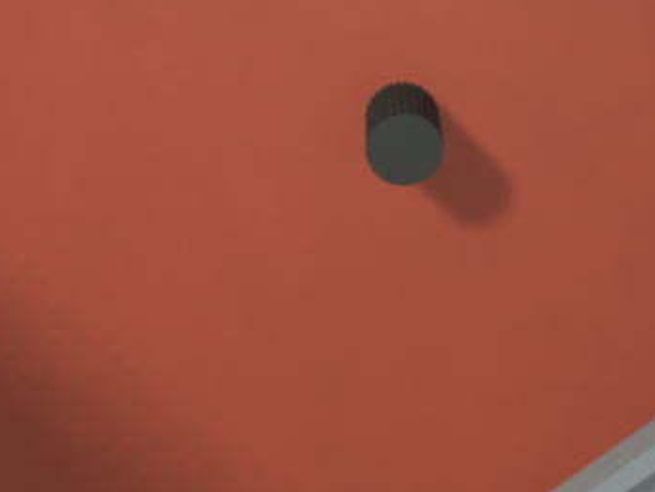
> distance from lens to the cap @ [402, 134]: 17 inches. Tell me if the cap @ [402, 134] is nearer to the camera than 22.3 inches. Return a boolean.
True
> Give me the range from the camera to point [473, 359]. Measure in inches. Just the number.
19.9
